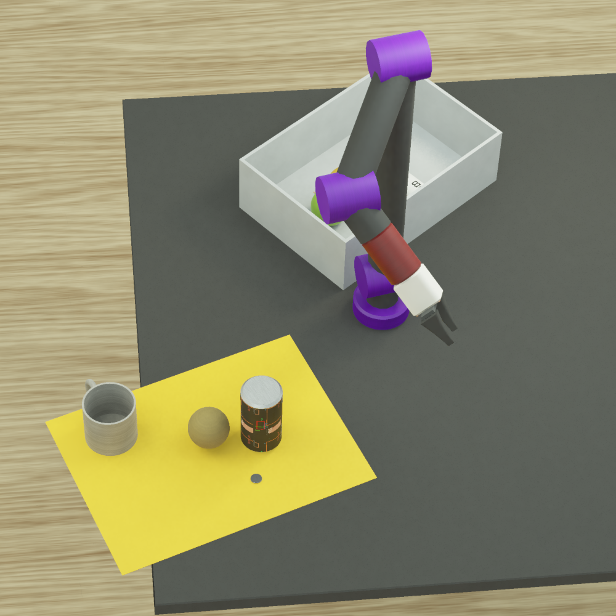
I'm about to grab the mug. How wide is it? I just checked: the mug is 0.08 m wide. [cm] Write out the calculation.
True span = 8.0 cm (your figure)
No estimate is needed, so the answer is 8.0 cm.
